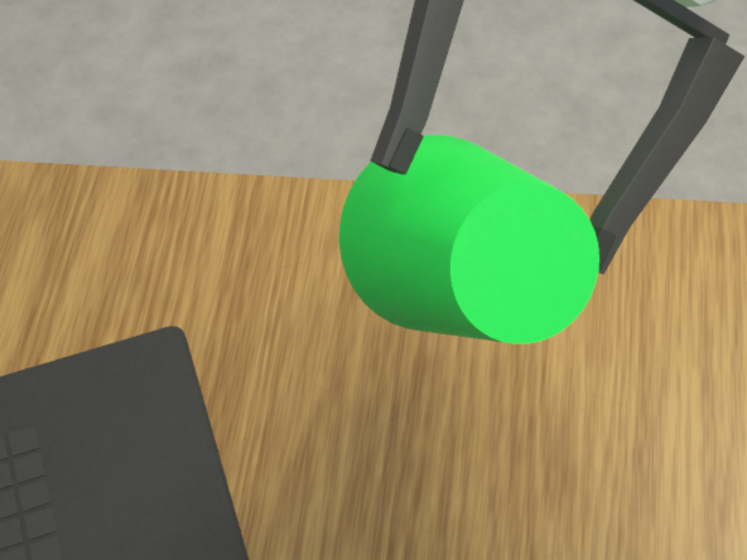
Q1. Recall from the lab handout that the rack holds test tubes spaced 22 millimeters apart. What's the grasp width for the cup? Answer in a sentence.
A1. Edge to edge, the cup spans 77 millimeters.

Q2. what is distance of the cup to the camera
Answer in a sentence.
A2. The distance from the camera to the cup is 513 millimeters.

